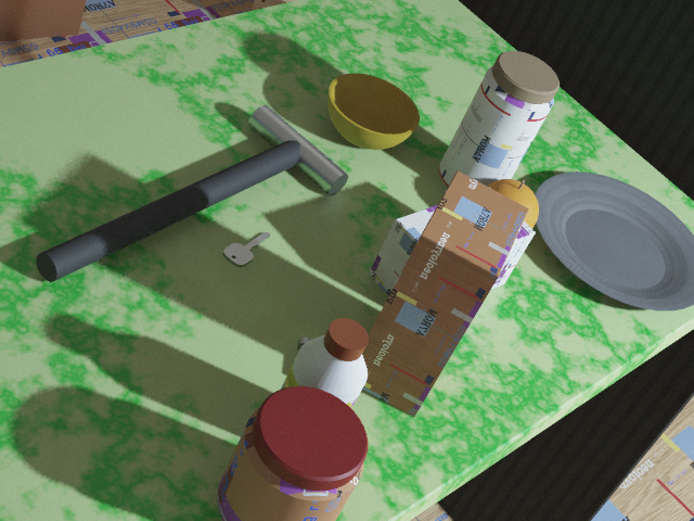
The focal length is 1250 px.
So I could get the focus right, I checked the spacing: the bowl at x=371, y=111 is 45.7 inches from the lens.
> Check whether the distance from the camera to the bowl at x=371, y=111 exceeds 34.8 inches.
Yes
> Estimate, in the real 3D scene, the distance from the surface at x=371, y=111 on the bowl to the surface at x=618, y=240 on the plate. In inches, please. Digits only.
10.2
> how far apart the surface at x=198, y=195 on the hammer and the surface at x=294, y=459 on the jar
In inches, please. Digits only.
11.9
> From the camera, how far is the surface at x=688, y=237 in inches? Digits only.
46.4
